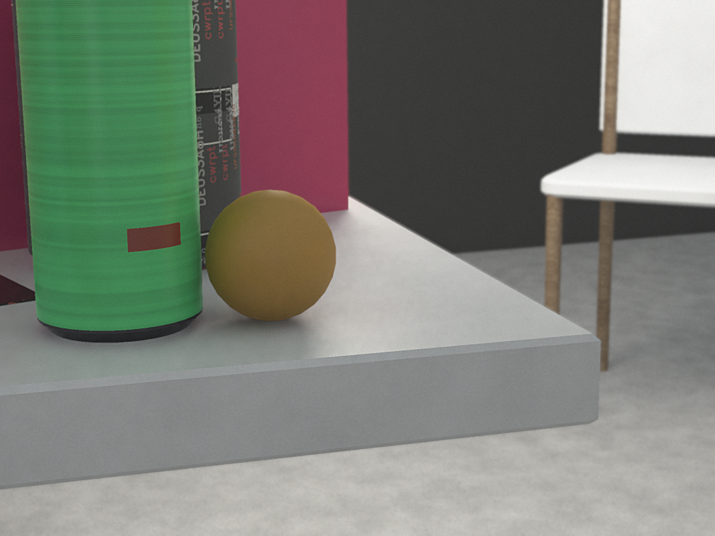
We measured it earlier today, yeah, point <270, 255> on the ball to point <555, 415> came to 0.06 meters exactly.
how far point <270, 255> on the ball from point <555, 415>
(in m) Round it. 0.06 meters
